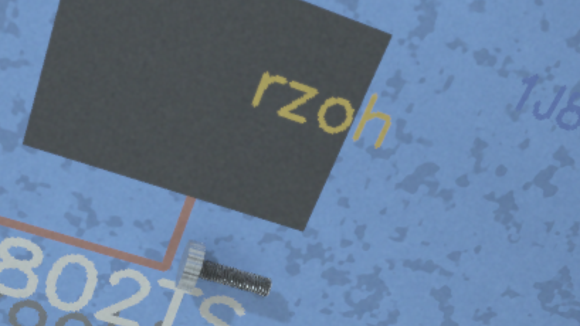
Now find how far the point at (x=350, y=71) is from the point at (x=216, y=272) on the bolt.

6.8 cm

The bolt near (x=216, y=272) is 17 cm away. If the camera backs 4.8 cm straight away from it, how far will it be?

21.8 cm

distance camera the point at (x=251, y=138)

16.6 cm

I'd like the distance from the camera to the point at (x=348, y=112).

16.7 cm

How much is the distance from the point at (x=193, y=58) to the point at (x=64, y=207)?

5.6 cm

